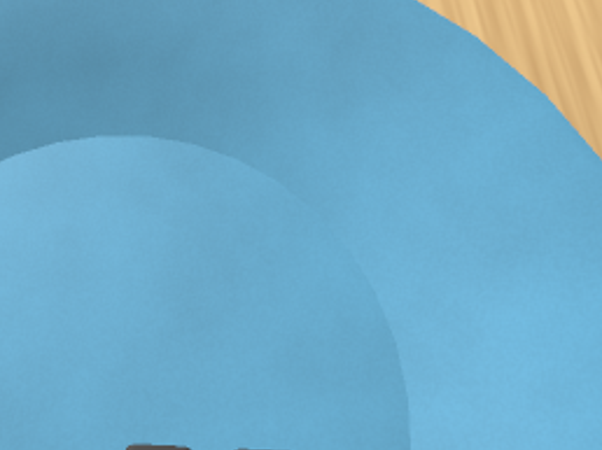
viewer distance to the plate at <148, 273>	17.1 cm
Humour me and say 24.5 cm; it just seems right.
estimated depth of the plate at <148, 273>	17.1 cm
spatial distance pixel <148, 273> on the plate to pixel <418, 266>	5.8 cm
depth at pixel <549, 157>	16.3 cm
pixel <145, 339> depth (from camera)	16.6 cm
